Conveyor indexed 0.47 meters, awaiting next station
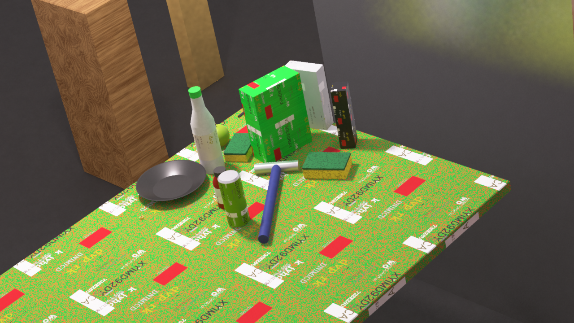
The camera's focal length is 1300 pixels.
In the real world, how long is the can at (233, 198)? 0.14 meters
